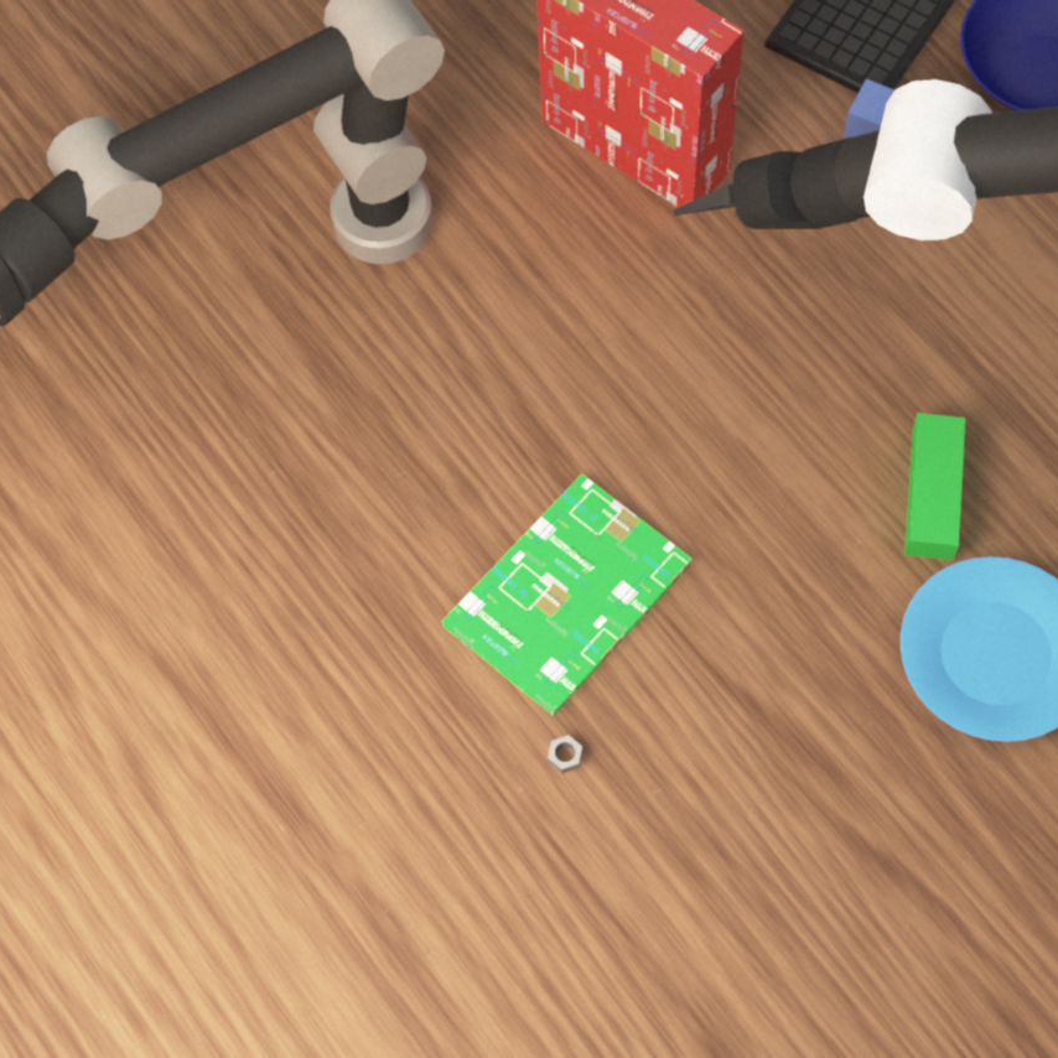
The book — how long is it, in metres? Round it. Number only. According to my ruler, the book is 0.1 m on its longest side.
0.1
